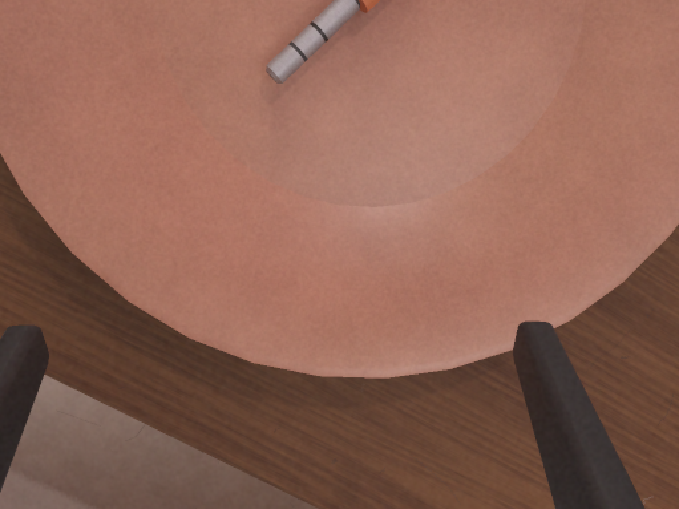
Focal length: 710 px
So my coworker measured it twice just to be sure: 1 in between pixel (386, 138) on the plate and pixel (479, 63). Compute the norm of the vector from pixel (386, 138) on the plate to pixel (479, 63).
1 in

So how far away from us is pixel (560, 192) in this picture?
6.1 in

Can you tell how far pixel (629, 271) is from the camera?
6 in

